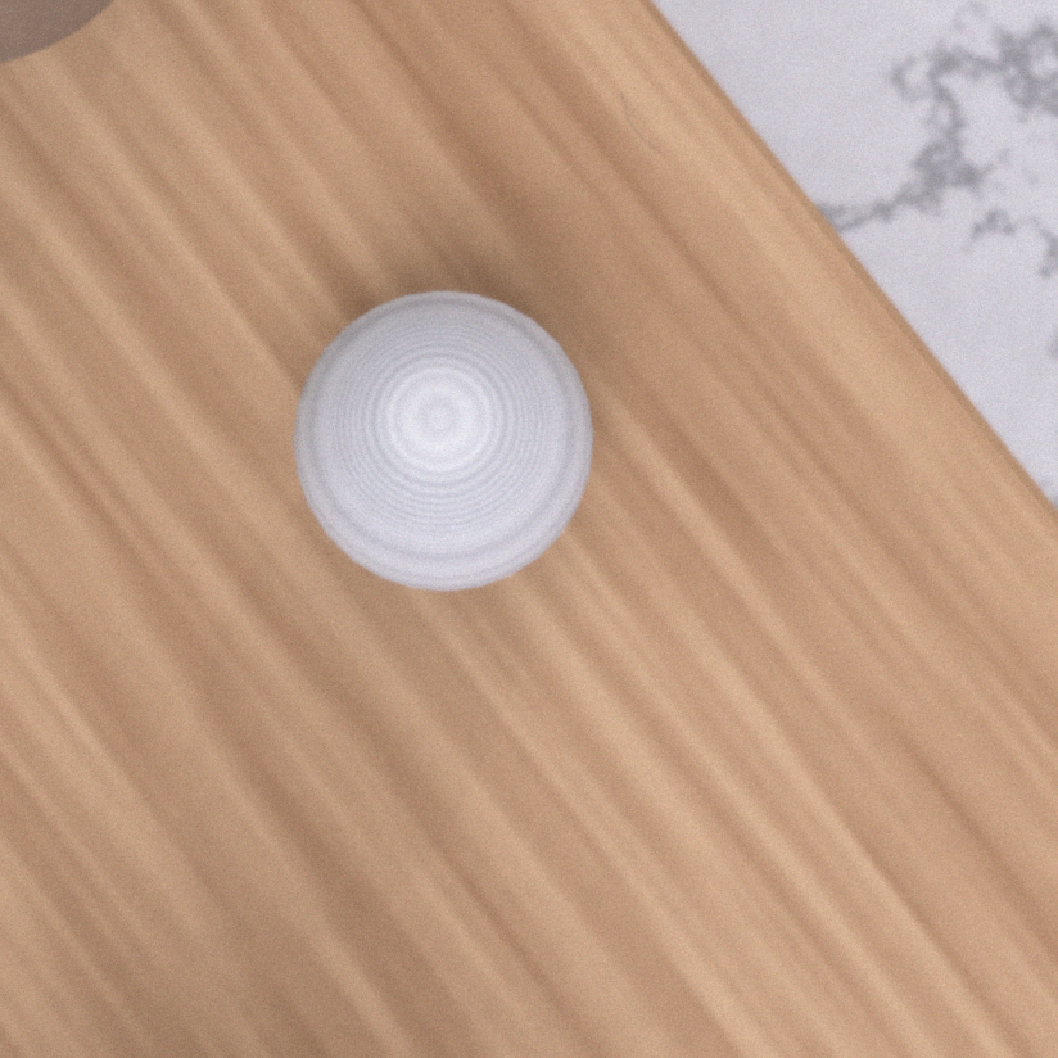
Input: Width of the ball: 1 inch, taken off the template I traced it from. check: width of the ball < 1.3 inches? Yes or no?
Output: Yes.
